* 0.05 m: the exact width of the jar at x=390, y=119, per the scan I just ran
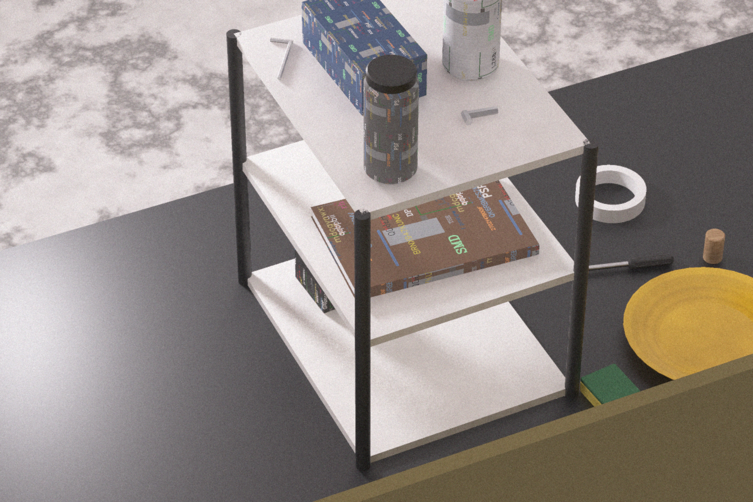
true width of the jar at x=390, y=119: 0.05 m
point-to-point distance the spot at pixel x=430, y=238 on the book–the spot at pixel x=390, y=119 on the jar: 0.26 m
